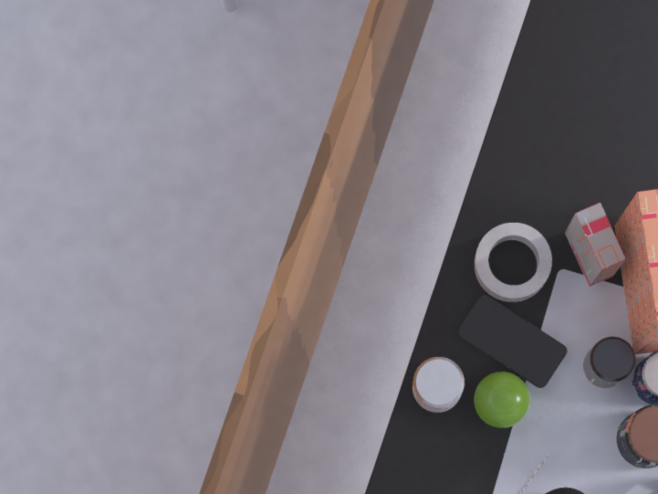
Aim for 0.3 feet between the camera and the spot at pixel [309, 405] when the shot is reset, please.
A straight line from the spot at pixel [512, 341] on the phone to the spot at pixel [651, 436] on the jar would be 0.9 feet long.
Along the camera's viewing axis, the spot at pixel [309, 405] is 12.8 feet out.
